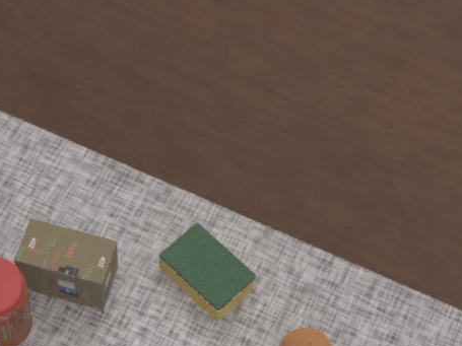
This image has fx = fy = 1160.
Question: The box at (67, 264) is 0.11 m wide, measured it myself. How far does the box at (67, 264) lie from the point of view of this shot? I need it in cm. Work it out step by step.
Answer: Real span = 11.0 cm (as stated)
Endpoints: (19, 251), (114, 277)
Span in pixels = √((114 - 19)² + (277 - 251)²) = 98 px
Distance = focal length · real span / span in pixels = 1160 · 11.0 / 98 = 130.2 cm
